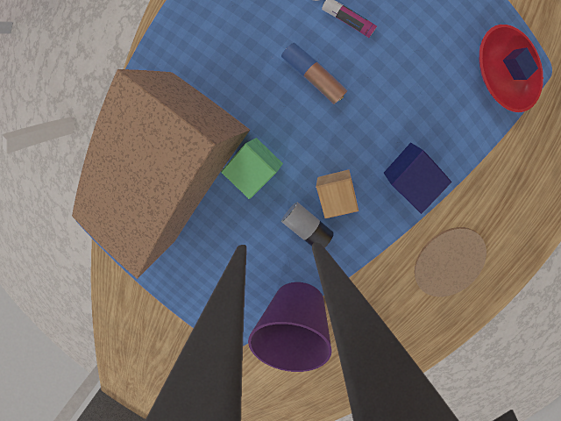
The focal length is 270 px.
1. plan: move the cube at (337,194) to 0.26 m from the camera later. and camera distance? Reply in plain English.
It's about 0.233 m away.
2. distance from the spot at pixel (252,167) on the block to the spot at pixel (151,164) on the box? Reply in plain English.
They're about 0.087 m apart.
